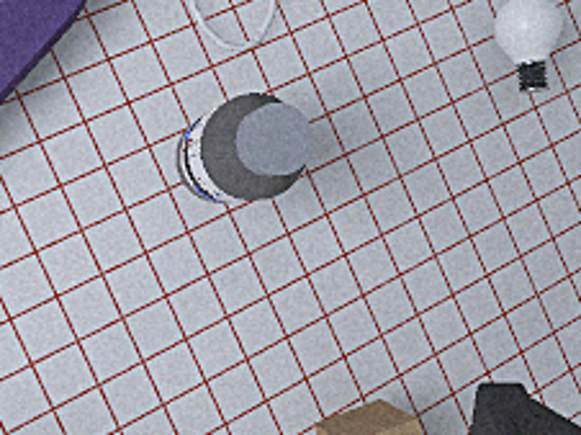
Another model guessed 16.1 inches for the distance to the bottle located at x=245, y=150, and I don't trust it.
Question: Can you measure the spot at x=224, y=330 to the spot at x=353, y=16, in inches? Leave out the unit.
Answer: 7.6

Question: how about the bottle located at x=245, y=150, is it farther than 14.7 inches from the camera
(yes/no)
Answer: No.

